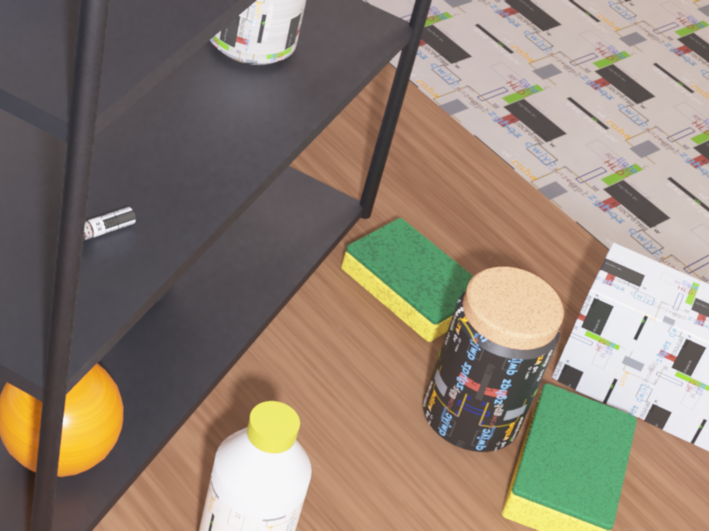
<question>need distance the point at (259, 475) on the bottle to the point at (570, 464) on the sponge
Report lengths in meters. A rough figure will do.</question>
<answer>0.27</answer>
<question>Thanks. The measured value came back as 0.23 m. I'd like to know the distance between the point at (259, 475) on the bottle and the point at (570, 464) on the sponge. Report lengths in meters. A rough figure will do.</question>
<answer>0.23</answer>
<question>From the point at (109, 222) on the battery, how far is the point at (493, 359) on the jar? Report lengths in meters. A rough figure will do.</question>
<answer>0.25</answer>
